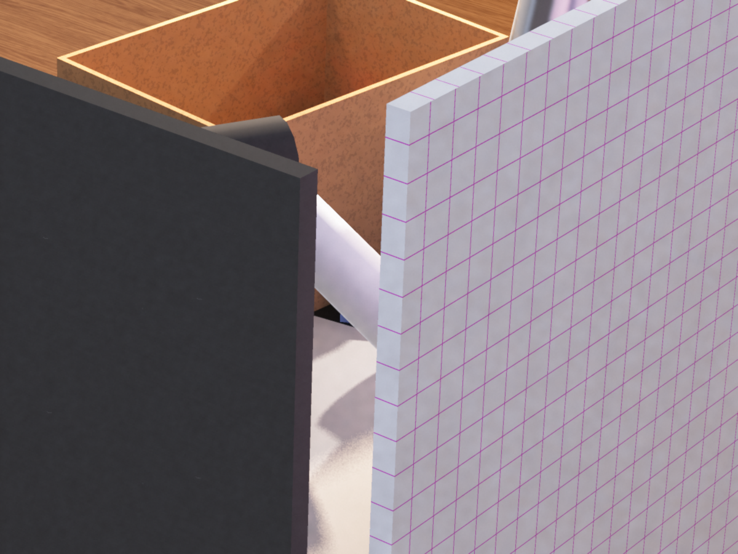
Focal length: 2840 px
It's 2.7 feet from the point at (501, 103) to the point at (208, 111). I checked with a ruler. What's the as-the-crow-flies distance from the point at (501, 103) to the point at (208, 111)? 2.7 feet.
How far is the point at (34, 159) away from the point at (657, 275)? 1.3 feet.
